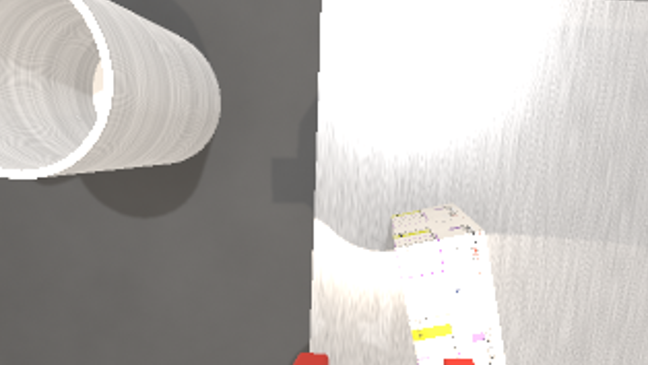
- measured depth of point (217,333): 12 inches.
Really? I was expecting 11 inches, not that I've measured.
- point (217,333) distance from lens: 12 inches.
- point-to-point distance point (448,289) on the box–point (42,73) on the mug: 9 inches.
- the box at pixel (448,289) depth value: 8 inches.
